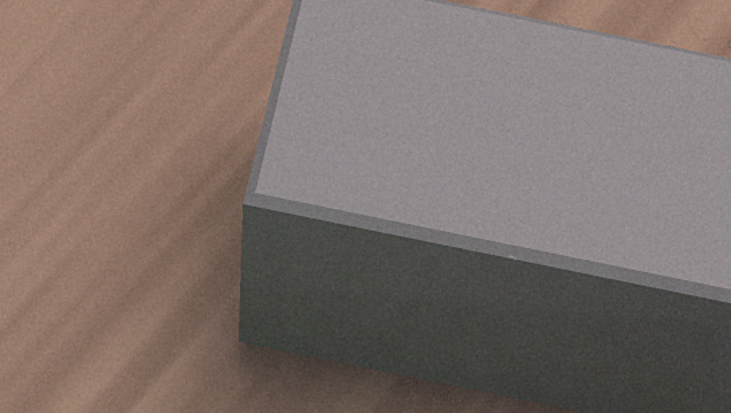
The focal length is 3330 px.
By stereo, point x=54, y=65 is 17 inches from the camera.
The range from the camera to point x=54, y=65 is 17 inches.
